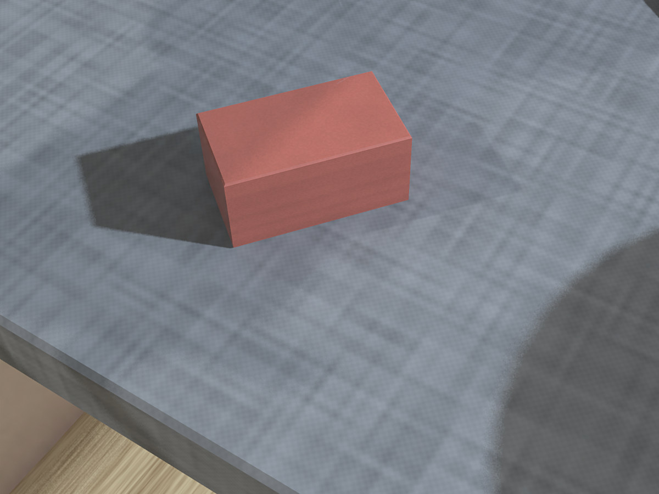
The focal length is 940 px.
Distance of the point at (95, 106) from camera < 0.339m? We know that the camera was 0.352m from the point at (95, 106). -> nope
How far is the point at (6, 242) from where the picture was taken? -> 0.309m
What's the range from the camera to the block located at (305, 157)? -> 0.289m
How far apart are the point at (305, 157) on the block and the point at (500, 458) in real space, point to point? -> 0.107m
